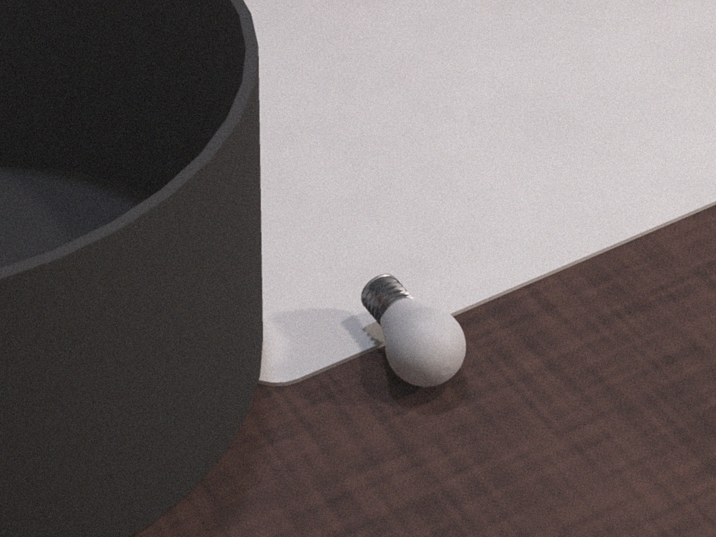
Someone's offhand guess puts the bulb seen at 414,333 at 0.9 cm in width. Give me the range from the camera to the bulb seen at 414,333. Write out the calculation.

True size ≈ 1.8 cm
Edges: (388, 361), (426, 305)
Size in pixels = √((426 − 388)² + (361 − 305)²) = 68 px
Focal length ≈ 1570 px
Depth = focal length × true size / size in pixels = 1570 × 1.8 / 68 = 41.6 cm
